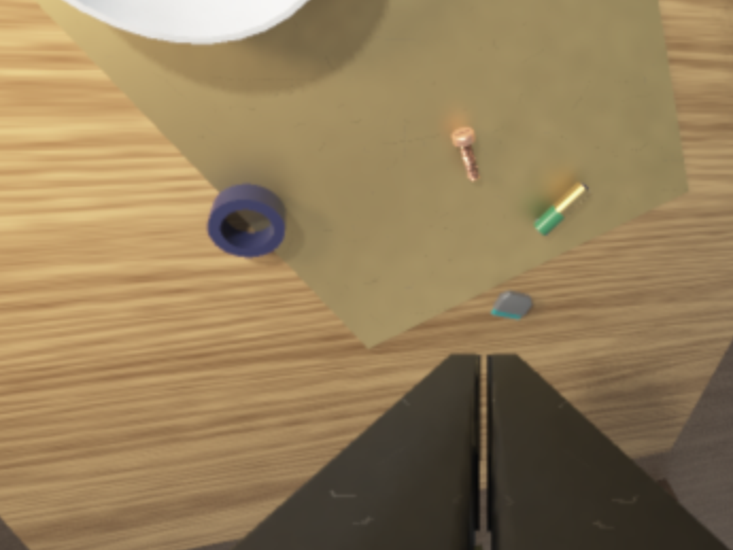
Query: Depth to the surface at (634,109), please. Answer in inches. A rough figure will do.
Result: Approximately 13 in
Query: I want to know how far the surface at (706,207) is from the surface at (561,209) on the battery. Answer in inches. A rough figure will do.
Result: Approximately 6 in
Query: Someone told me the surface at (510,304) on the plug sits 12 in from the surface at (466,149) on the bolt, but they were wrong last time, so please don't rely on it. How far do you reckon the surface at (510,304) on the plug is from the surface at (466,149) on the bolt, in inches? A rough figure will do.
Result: Approximately 7 in
